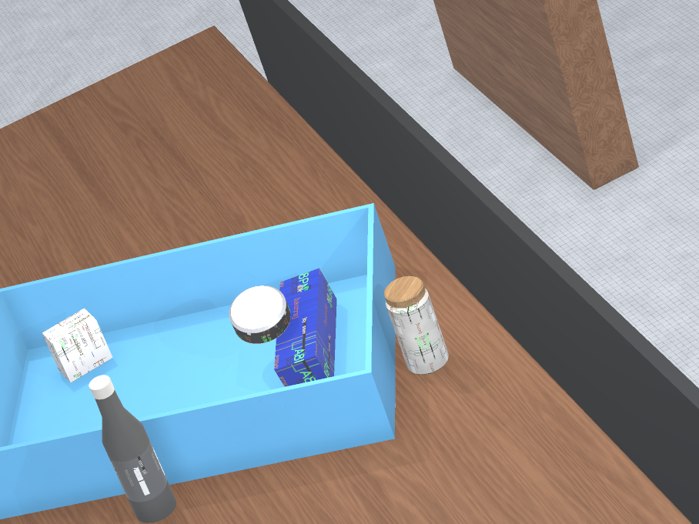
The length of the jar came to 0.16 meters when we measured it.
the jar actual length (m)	0.16
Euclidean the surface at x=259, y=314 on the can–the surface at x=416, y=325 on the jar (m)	0.27
